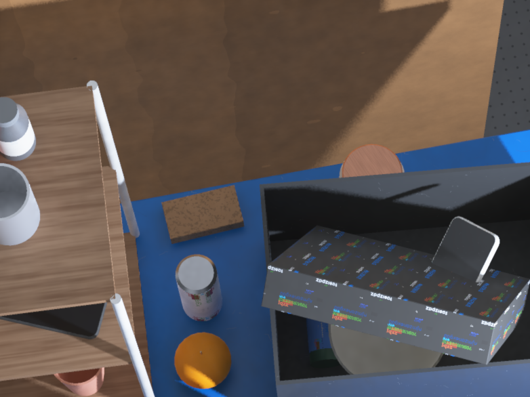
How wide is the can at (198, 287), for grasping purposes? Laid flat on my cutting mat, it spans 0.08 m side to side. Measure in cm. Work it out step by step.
Actual size = 8.0 cm (as stated)
So the width is 8.0 cm.
